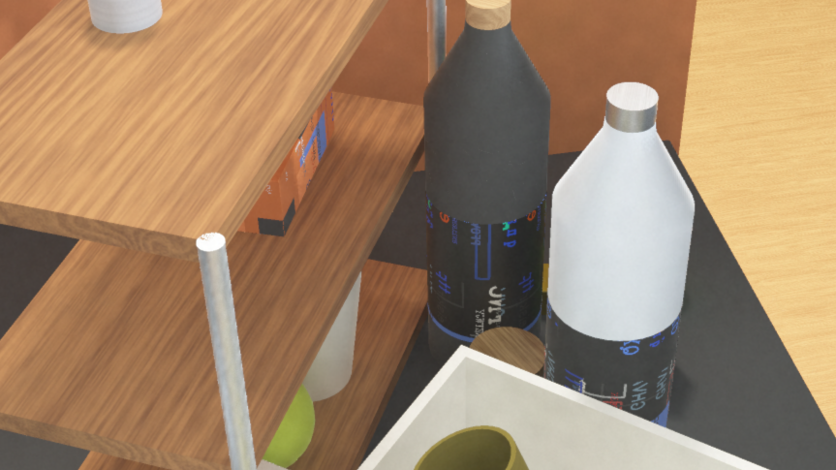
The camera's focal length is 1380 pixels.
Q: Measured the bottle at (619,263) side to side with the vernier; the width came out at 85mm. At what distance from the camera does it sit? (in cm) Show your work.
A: True size = 8.5 cm (from the question)
Edge pixels: (550, 242), (687, 259)
Size in pixels = √((687 − 550)² + (259 − 242)²) = 138 px
Distance = focal length × true size ÷ size in pixels = 1380 × 8.5 ÷ 138 = 85.0 cm
